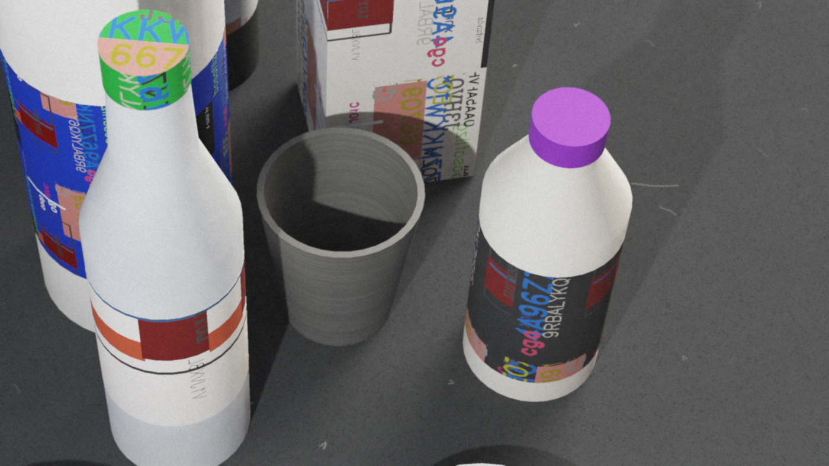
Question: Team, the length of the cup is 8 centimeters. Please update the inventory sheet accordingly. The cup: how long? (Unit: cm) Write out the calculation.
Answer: Actual span = 8.0 cm (from the question)
No estimate is needed, so the answer is 8.0 cm.
